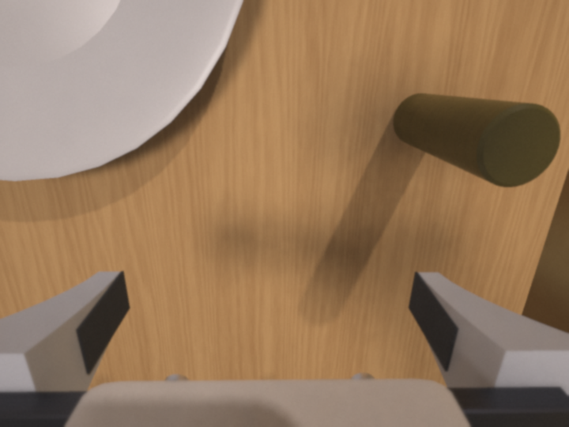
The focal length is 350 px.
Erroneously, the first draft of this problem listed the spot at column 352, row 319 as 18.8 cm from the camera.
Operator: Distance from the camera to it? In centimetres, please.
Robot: About 22.1 cm
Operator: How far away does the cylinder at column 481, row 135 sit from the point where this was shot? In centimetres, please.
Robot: About 10.4 cm
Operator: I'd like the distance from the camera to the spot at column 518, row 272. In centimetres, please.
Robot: About 21.4 cm
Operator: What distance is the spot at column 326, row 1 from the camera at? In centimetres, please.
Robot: About 15.7 cm
